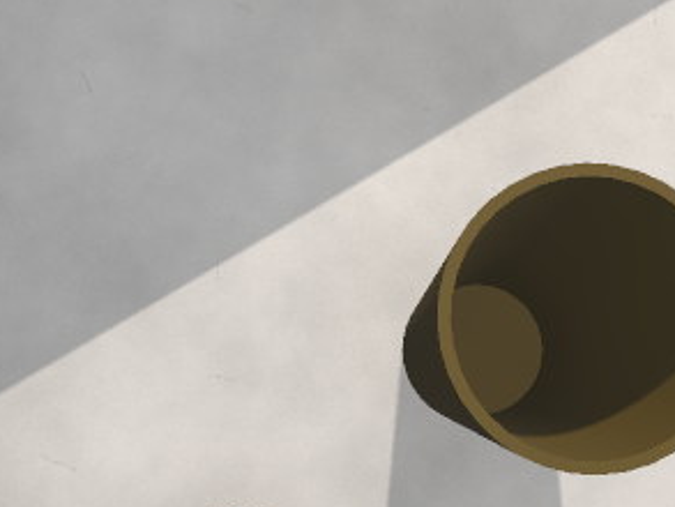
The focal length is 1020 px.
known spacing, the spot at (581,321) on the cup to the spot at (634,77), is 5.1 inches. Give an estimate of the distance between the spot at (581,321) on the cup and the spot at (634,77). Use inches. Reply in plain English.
It comes to 5.1 inches.

